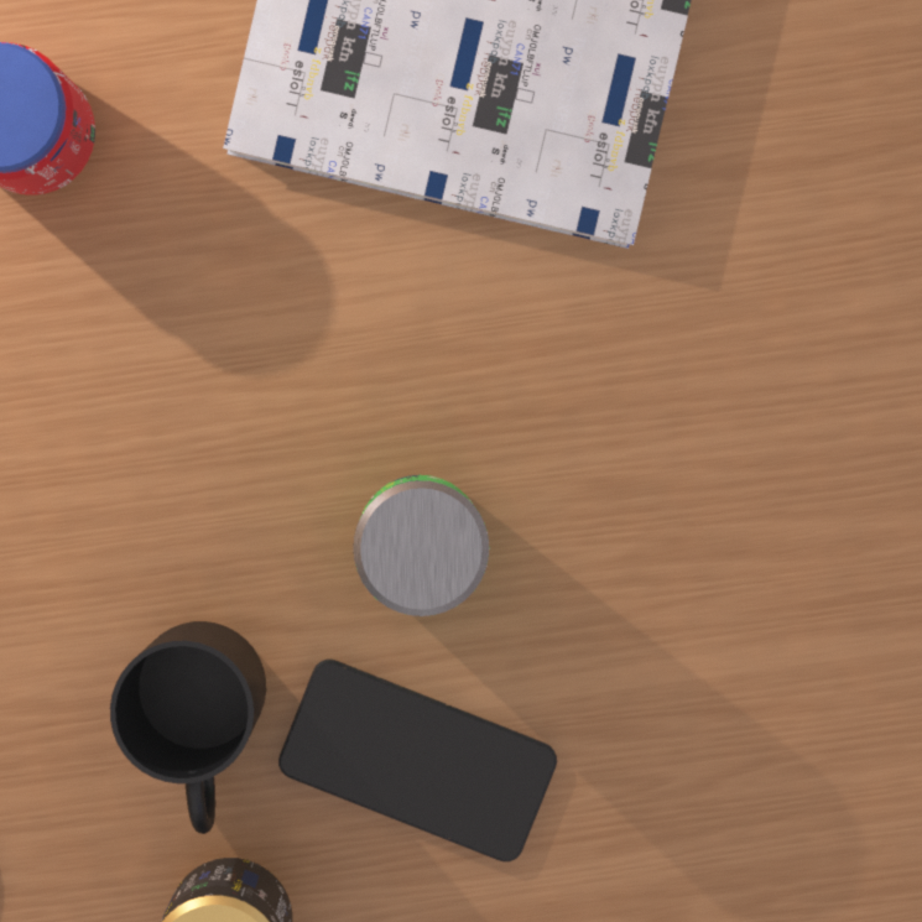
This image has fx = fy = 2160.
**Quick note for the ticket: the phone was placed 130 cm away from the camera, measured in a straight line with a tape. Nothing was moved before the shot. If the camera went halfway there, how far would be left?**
65 cm

